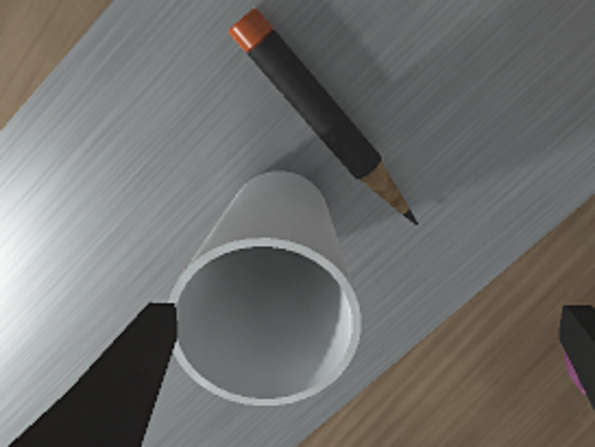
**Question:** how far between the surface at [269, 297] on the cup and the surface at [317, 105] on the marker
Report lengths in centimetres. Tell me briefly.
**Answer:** About 8.6 centimetres apart.

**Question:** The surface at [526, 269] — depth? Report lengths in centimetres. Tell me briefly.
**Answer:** Approximately 29.7 centimetres.

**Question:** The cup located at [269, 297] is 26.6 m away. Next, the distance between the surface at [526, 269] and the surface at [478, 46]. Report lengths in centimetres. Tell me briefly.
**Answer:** Close to 11.8 centimetres.

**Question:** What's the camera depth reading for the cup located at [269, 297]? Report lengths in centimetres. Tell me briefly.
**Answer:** 26.6 m can't be right. It looks like about 26.6 centimetres.

